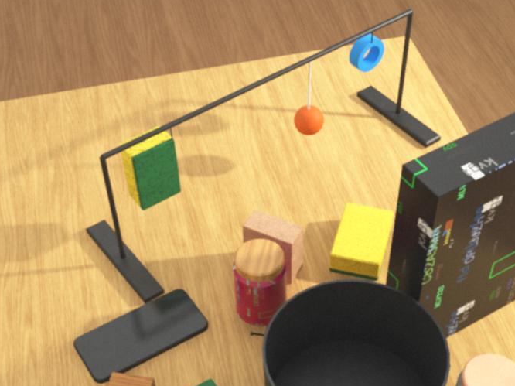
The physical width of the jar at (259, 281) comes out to 2.4 in.
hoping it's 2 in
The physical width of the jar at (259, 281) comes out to 2.4 in.
